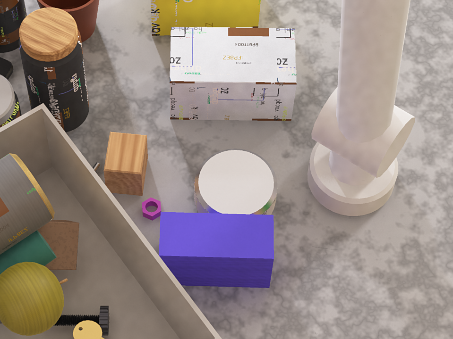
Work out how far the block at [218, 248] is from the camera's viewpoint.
approximately 119.9 cm
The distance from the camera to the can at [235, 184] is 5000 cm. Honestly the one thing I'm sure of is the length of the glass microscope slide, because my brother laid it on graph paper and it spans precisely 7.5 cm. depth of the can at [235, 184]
That 5000 cm doesn't fit this picture. I'd estimate 127.2 cm.
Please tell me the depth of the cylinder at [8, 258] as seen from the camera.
approximately 116.6 cm
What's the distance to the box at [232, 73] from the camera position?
approximately 128.9 cm
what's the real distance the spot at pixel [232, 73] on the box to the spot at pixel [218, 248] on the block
approximately 19.8 cm
